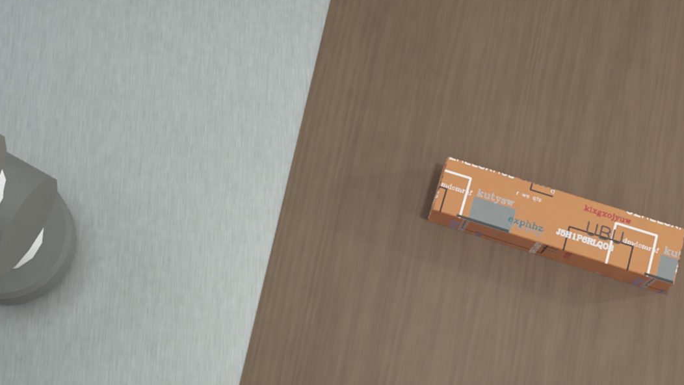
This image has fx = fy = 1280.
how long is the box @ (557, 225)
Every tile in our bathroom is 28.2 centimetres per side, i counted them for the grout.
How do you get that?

Depth ≈ 102.5 cm
Opposite edges: (437, 188), (678, 262)
Size in the image = √((678 - 437)² + (262 - 188)²) = 252 px
True size = depth · size in the image / focal length = 102.5 · 252 / 1280 = 20.2 cm
